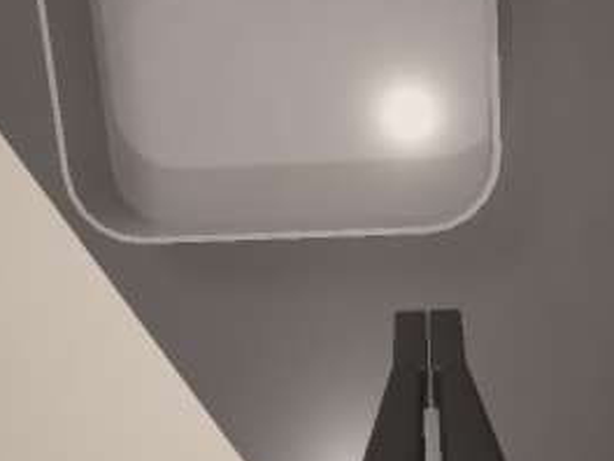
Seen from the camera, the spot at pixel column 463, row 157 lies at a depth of 25.3 cm.
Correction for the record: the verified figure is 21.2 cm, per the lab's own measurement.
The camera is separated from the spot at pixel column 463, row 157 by 21.2 cm.
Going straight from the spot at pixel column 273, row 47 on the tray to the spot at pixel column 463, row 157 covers 10.4 cm.
